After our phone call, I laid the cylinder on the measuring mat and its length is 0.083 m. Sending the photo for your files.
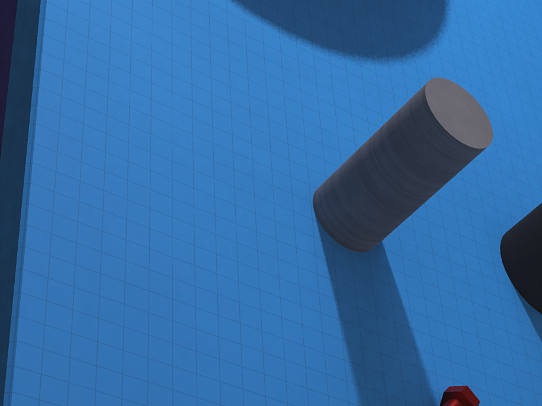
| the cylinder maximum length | 0.083 m. |
